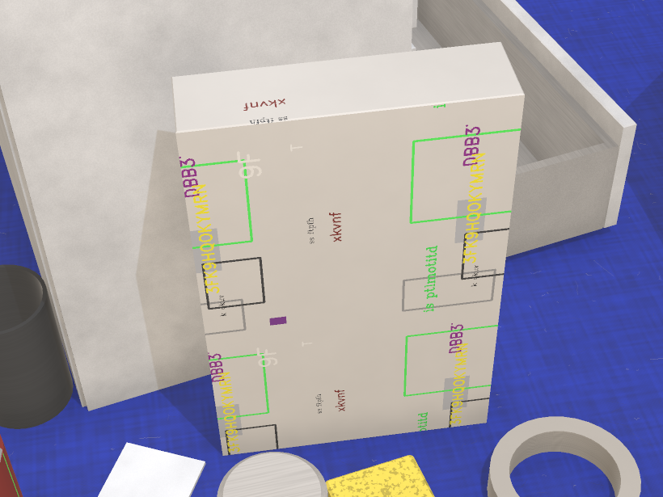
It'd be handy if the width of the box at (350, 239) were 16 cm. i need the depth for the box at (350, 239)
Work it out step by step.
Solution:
Actual size ≈ 19.8 cm
Opposite edges: (194, 266), (508, 233)
Apparent size = sqrt((508 - 194)^2 + (266 - 233)^2) = 316 px
Focal length ≈ 1160 px
Depth = focal length * actual size / apparent size = 1160 * 19.8 / 316 = 72.7 cm
